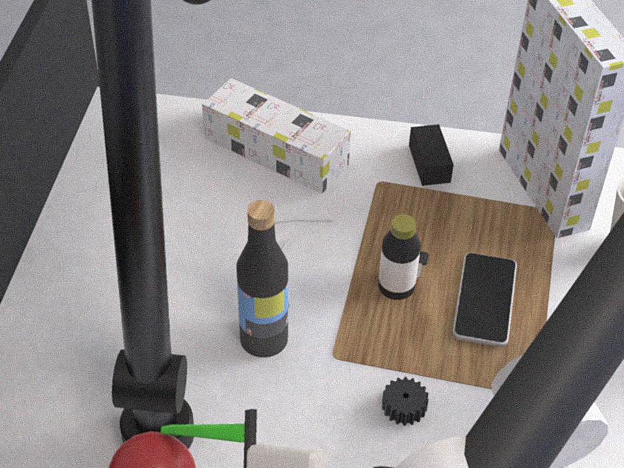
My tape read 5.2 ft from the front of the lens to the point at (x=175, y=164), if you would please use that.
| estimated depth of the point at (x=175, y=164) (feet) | 5.2 |
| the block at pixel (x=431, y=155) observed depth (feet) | 5.1 |
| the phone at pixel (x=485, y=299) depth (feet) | 4.6 |
